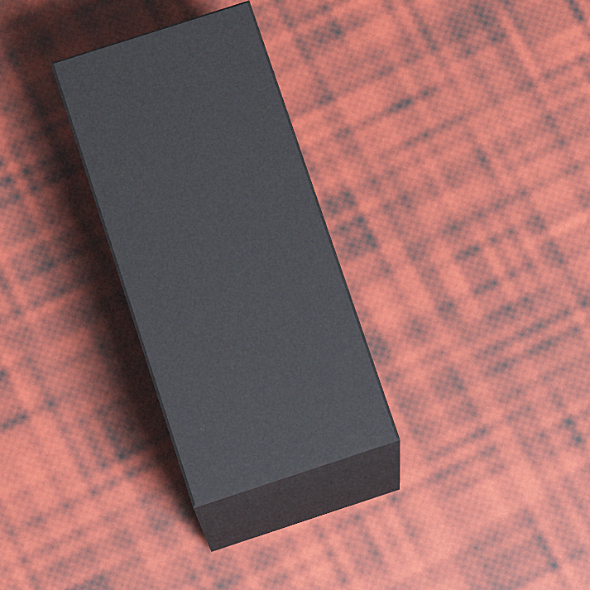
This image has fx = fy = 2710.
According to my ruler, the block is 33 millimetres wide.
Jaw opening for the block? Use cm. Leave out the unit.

3.3

